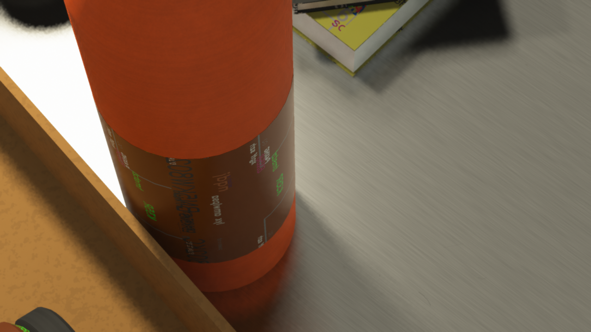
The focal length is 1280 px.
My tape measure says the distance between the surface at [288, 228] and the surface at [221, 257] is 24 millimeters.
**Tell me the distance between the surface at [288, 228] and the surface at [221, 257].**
It's 24 millimeters, as stated.

